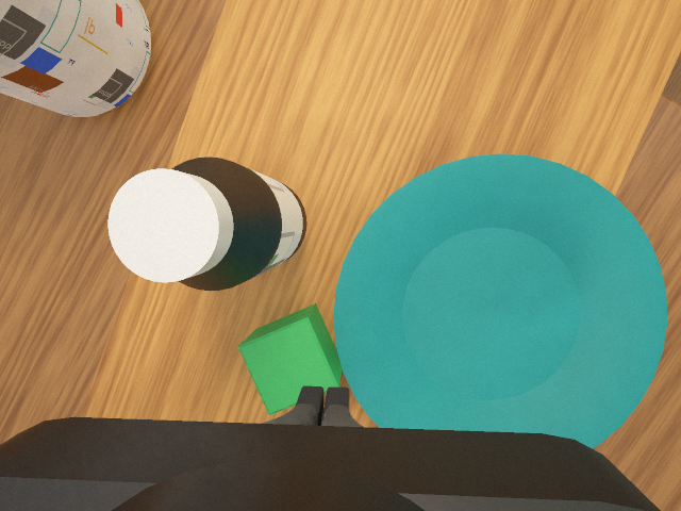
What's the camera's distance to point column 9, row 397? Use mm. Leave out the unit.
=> 249
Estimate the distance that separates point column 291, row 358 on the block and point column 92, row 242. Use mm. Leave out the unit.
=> 129
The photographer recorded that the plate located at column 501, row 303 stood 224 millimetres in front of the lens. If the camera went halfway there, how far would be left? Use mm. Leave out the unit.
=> 112
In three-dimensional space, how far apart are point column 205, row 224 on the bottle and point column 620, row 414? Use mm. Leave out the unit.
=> 212
